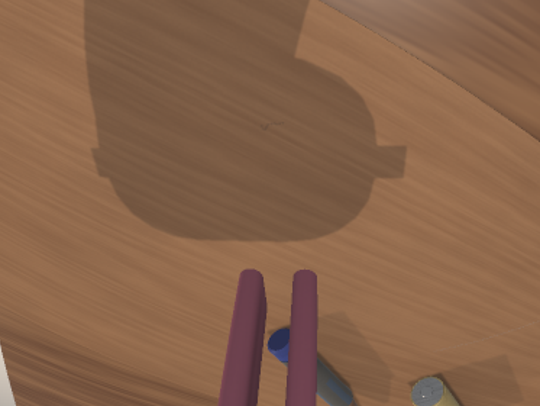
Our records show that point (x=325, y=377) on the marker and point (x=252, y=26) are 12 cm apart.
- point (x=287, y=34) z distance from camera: 8.9 cm.
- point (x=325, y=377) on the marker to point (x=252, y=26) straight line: 12 cm.
